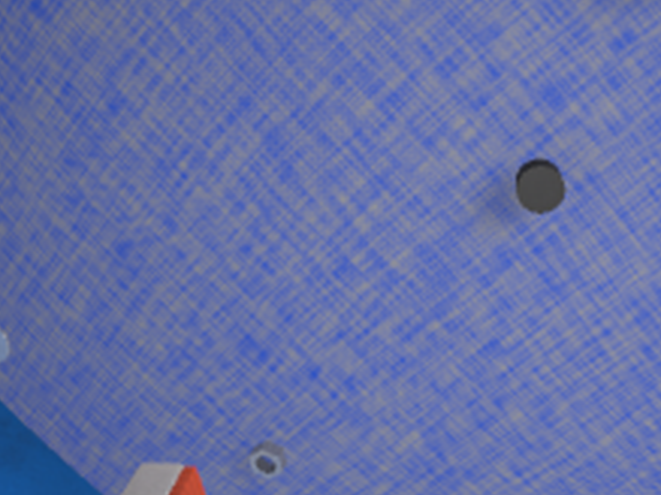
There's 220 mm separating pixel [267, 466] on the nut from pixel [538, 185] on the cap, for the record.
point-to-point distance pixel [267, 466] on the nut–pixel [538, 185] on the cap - 220 mm
